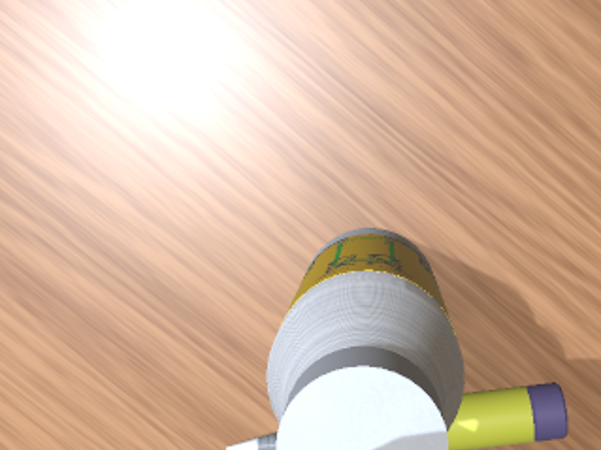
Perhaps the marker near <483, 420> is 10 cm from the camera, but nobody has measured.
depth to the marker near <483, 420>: 26 cm
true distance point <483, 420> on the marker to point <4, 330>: 16 cm
